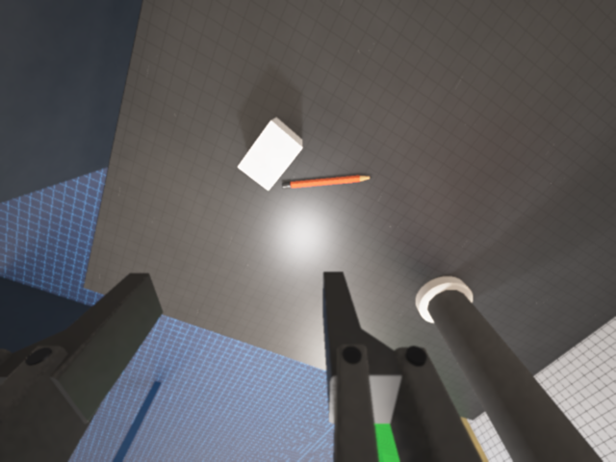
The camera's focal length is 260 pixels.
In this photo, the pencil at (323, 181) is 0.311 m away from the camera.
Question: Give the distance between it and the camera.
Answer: The depth is 0.311 m.

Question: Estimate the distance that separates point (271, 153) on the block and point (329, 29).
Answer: Straight line: 0.134 m.

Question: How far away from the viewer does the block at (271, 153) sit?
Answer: 0.246 m from the camera.

